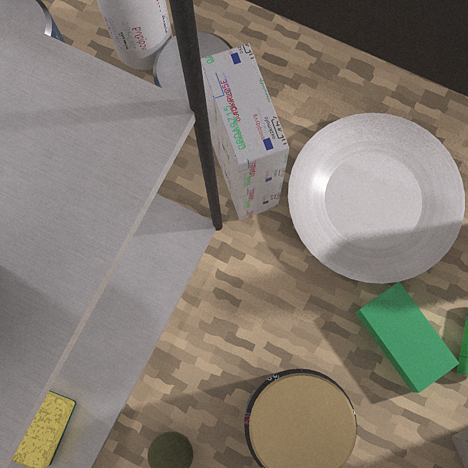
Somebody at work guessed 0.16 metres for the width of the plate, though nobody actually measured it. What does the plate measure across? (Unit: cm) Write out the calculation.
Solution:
Distance from the camera ≈ 62.7 cm
Opposite edges: (288, 198), (464, 198)
Span in pixels = 464 − 288 = 176 px
Focal length ≈ 660 px
True span = distance from the camera × span in pixels / focal length = 62.7 × 176 / 660 = 16.7 cm
